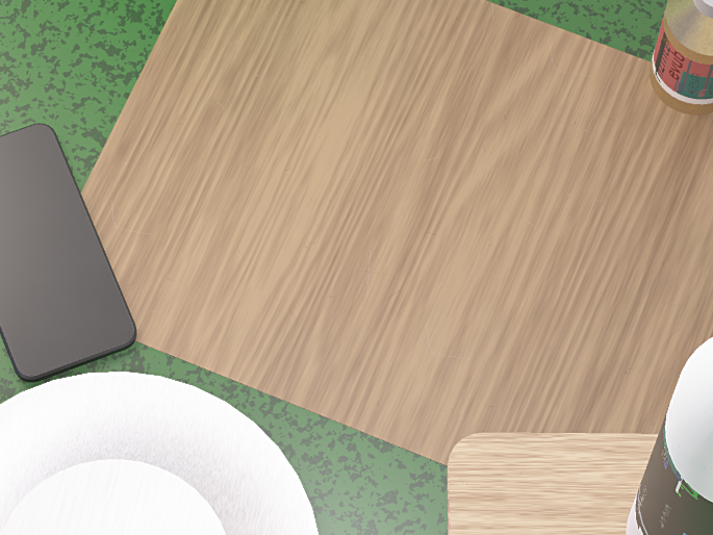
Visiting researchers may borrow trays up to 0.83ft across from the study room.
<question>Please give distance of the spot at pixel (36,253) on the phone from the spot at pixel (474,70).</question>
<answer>~1ft</answer>
